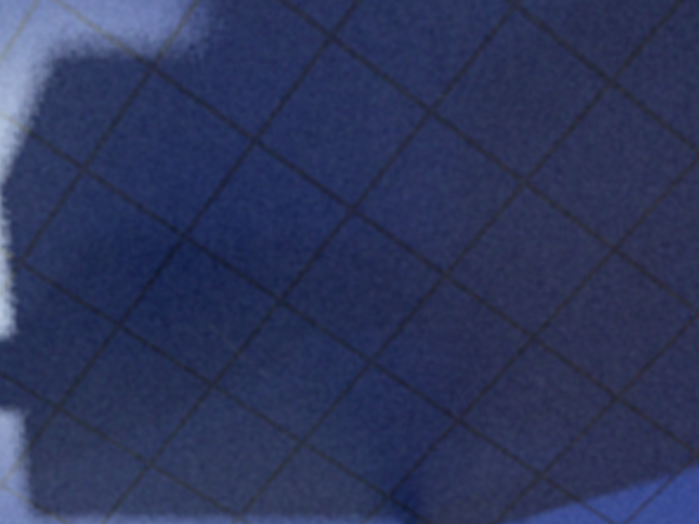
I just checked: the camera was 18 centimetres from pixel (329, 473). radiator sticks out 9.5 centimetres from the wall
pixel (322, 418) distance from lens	18 centimetres
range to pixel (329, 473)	18 centimetres
